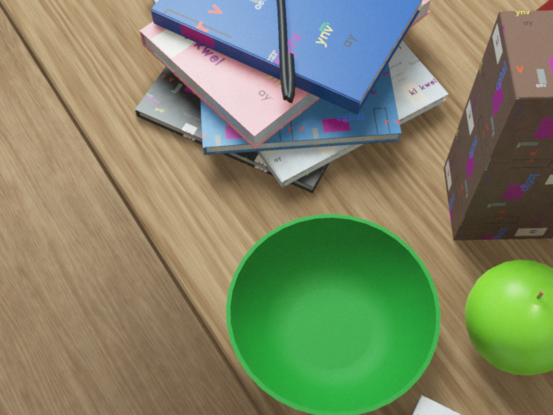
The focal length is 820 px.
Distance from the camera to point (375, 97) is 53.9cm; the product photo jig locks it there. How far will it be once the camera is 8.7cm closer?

45.2cm.

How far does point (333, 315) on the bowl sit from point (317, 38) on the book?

17.6cm.

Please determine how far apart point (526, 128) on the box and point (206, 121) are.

21.1cm.

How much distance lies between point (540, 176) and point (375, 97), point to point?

13.3cm.

